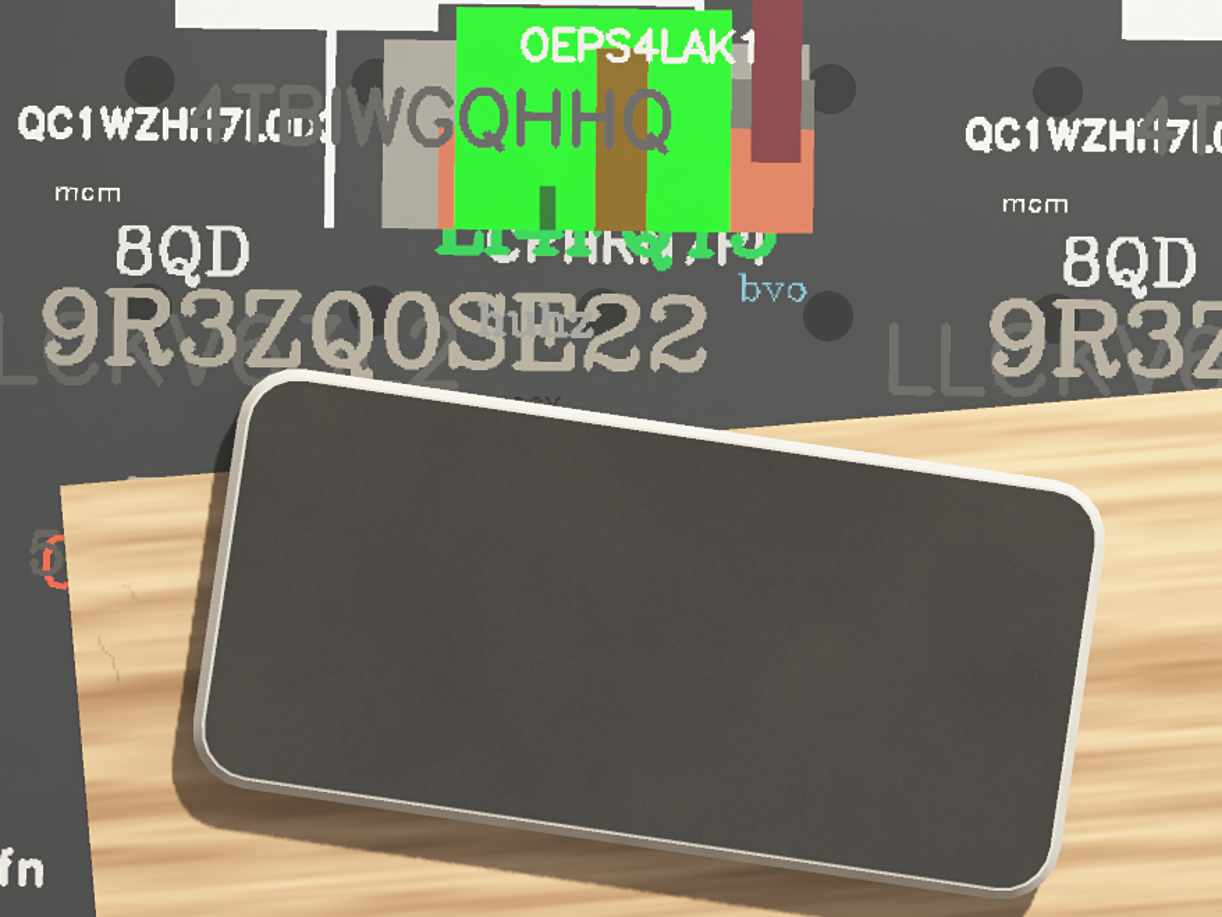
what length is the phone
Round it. 15 cm
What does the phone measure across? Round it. 7 cm
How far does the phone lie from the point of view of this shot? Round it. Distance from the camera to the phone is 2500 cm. That 2500 cm doesn't fit this picture. I'd estimate 84 cm.
